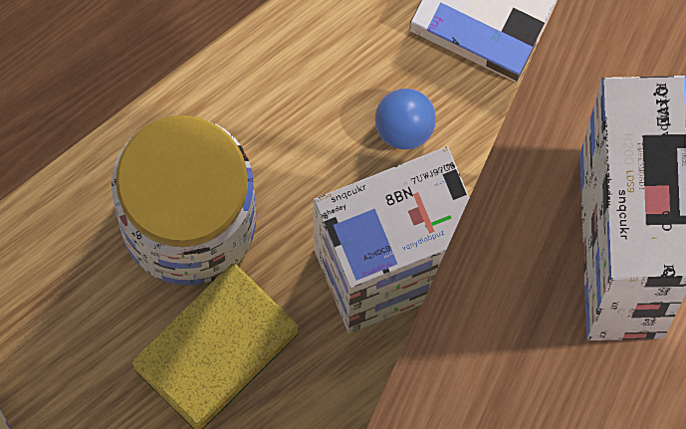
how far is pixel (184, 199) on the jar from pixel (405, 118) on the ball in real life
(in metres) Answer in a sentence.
As the crow flies, pixel (405, 118) on the ball to pixel (184, 199) on the jar is 0.2 m.
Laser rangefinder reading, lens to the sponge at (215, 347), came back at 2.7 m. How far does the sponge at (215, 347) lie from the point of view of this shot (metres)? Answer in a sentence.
Along the camera's viewing axis, the sponge at (215, 347) is 2.7 m out.
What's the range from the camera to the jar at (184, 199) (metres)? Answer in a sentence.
Seen from the camera, the jar at (184, 199) lies at a depth of 2.6 m.
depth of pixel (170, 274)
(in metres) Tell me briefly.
Measured from the camera, pixel (170, 274) is 2.7 m away.
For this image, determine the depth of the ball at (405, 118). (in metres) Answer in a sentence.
The range from the camera to the ball at (405, 118) is 2.7 m.
